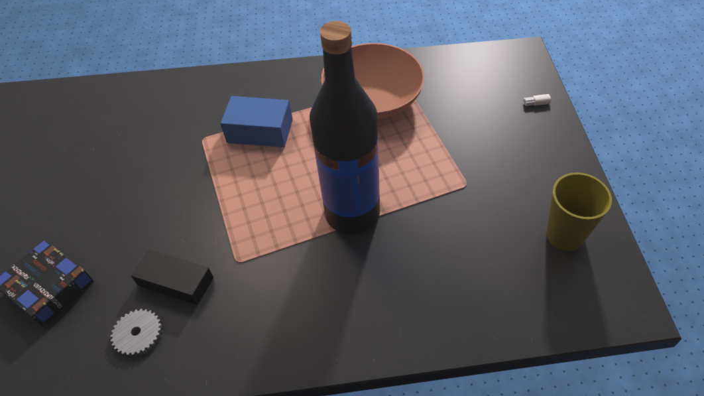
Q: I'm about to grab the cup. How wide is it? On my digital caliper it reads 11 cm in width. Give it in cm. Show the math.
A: Physical size = 11.0 cm, as given
So the width is 11.0 cm.
